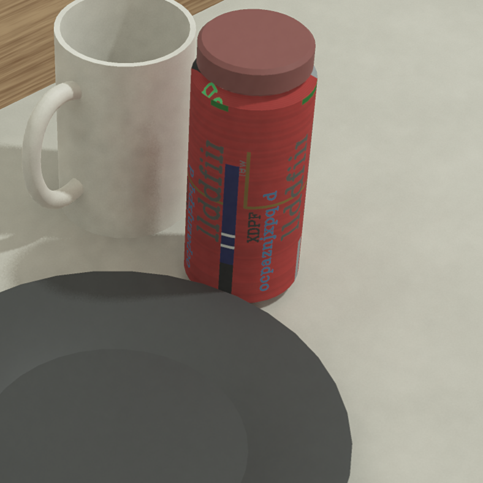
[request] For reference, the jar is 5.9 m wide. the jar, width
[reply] 5.9 m can't be right. It looks like about 5.9 cm.
